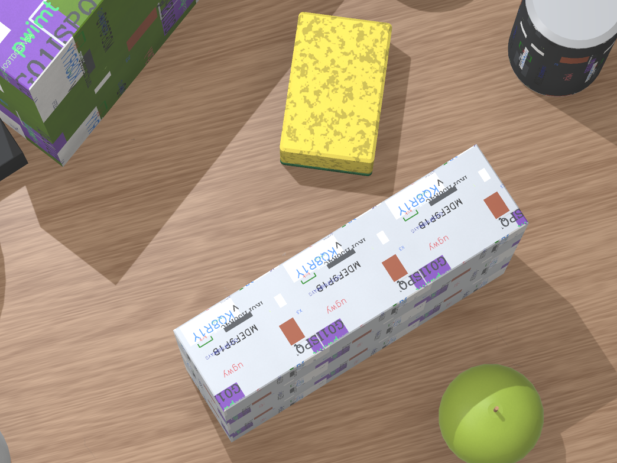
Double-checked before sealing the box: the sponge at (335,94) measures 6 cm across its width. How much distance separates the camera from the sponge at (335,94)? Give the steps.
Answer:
Real span = 6.0 cm (from the question)
Edges: (288, 87), (382, 100)
Span in pixels = sqrt((382 - 288)^2 + (100 - 87)^2) = 95 px
Focal length: about 2190 px
Distance from the camera = focal length * real span / span in pixels = 2190 * 6.0 / 95 = 138.3 cm
